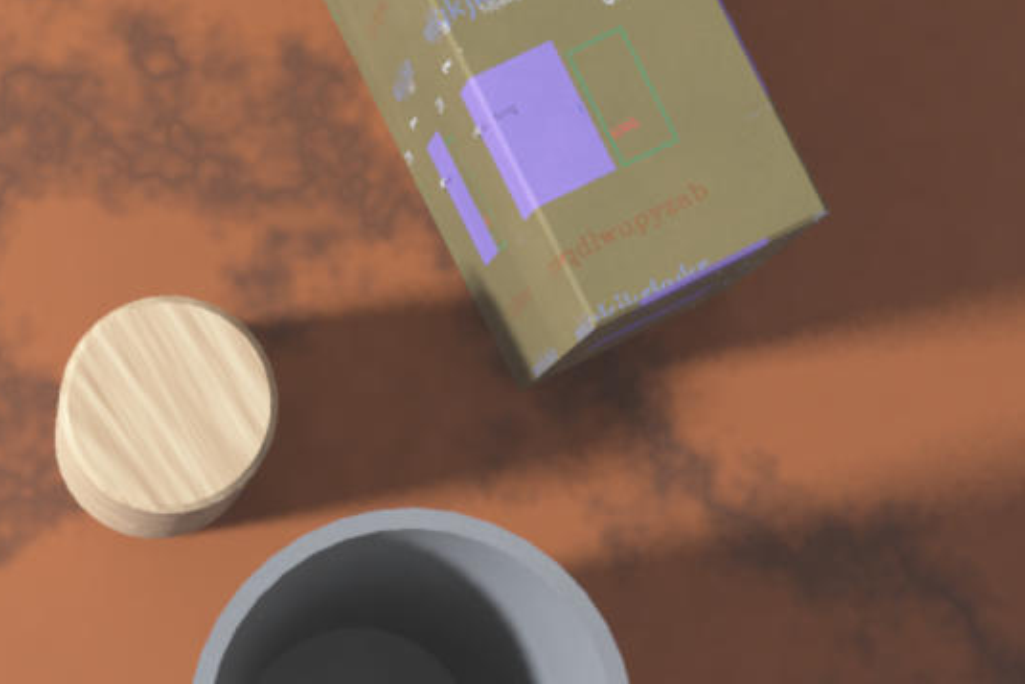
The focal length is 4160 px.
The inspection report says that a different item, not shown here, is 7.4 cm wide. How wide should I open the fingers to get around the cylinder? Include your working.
Depth ~ 65.3 cm
Opposite edges: (71, 355), (249, 474)
Apparent size = sqrt((249 - 71)**2 + (474 - 355)**2) = 214 px
True size = depth * apparent size / focal length = 65.3 * 214 / 4160 = 3.4 cm
